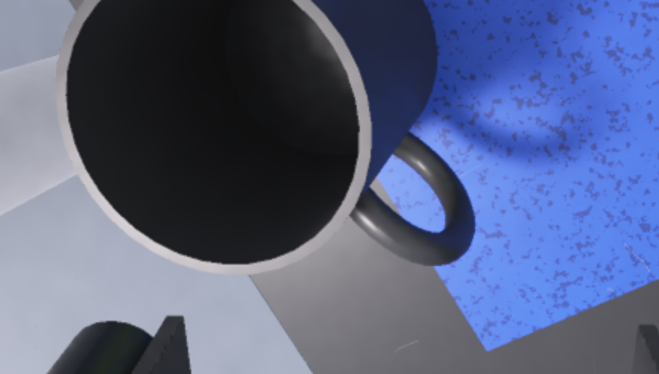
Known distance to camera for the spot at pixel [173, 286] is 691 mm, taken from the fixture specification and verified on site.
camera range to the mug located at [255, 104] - 265 mm
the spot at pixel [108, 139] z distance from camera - 199 mm
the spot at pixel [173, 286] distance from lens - 691 mm
